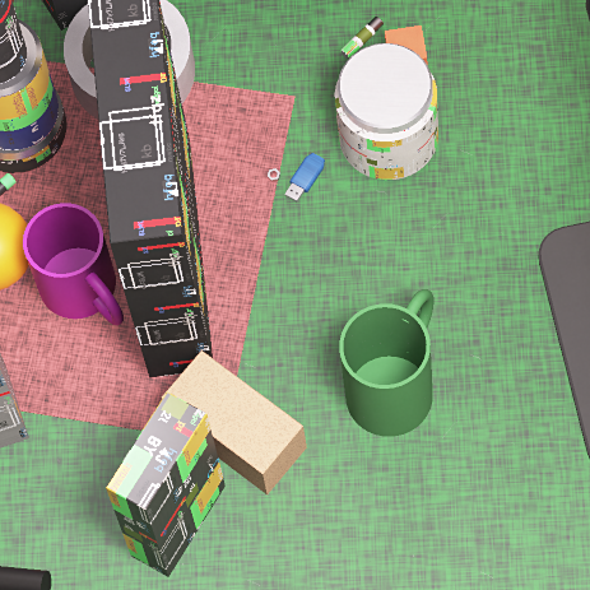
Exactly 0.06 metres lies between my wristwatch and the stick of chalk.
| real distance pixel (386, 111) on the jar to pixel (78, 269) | 0.29 metres |
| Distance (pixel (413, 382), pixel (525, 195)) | 0.25 metres |
